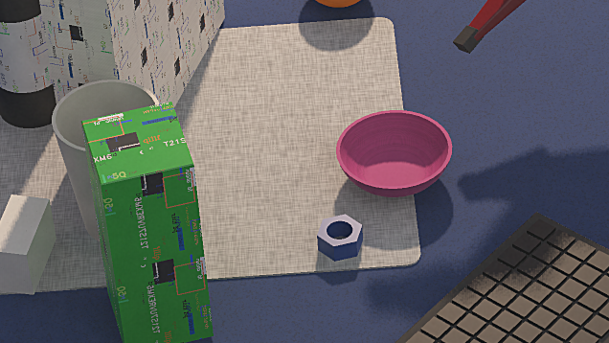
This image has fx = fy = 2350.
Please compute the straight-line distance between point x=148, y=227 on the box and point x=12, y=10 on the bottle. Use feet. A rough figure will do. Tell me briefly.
Just about 1 ft.

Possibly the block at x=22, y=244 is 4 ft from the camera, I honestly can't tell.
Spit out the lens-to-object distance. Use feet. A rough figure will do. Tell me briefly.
Close to 6 ft.

